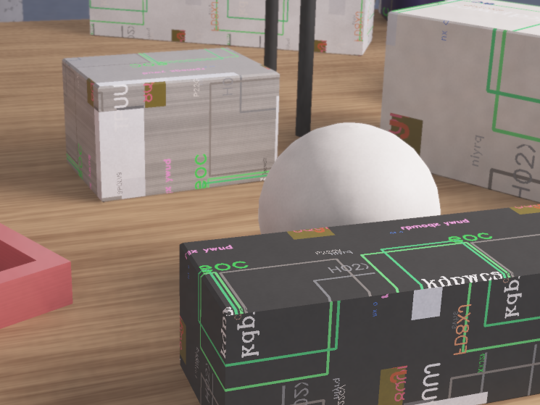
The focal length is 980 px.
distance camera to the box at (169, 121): 0.39 m.
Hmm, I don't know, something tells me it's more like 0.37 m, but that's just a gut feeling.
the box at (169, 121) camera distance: 0.39 m.
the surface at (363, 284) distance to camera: 0.24 m.
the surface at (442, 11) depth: 0.43 m.
